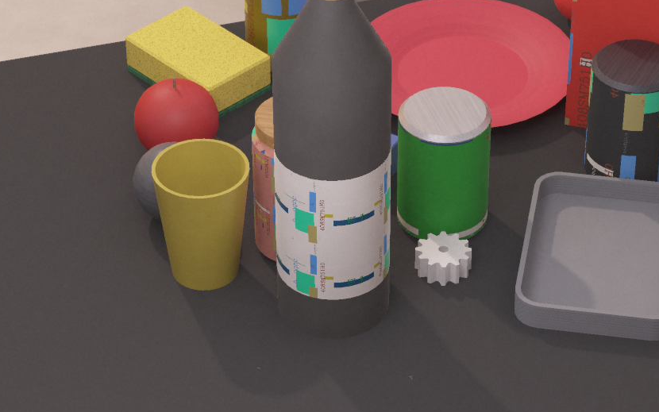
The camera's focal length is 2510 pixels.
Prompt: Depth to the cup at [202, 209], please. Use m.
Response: 1.93

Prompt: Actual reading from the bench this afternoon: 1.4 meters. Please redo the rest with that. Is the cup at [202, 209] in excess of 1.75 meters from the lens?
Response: no

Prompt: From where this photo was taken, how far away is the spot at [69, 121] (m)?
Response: 1.58

